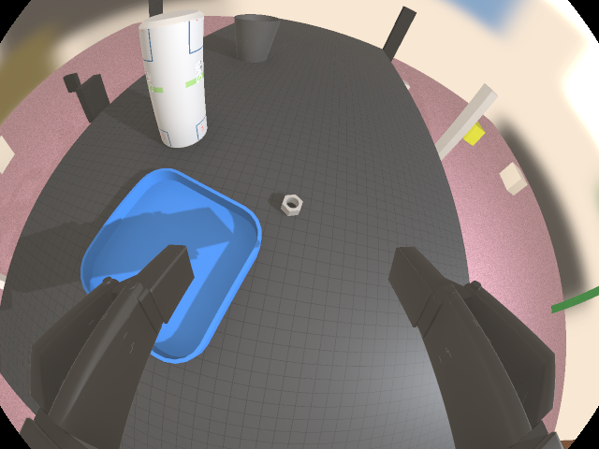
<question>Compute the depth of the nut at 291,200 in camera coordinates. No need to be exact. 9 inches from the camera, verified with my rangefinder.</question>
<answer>9 inches</answer>
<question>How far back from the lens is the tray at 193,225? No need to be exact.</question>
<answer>Approx. 8 inches</answer>
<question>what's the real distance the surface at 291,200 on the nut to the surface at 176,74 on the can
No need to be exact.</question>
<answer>Approx. 7 inches</answer>
